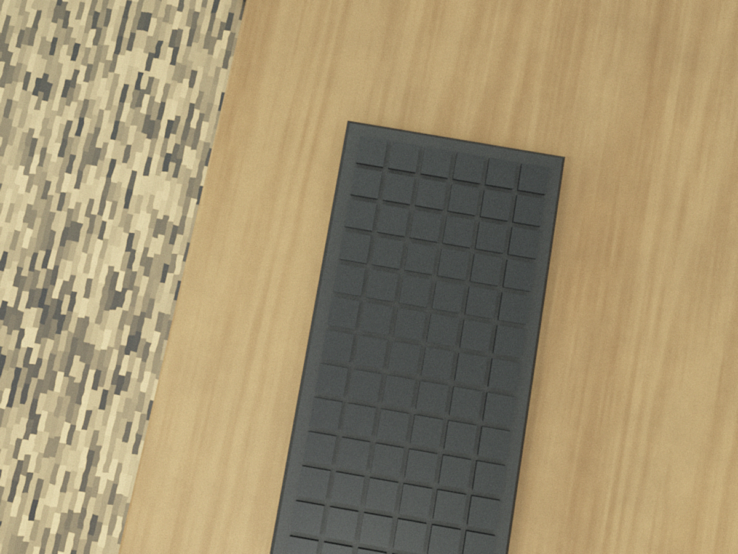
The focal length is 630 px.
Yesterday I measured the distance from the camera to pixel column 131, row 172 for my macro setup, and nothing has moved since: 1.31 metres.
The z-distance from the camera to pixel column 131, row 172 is 1.31 metres.
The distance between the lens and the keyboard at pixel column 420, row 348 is 0.36 metres.
